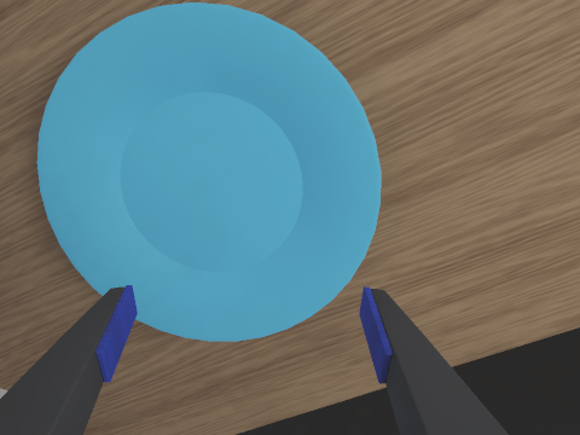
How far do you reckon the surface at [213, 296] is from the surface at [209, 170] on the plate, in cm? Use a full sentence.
The distance from the surface at [209, 170] on the plate to the surface at [213, 296] is 7.7cm.

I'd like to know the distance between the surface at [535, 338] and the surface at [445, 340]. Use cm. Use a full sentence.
As the crow flies, the surface at [535, 338] to the surface at [445, 340] is 5.2cm.

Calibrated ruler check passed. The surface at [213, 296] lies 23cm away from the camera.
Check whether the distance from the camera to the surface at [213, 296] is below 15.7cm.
nope

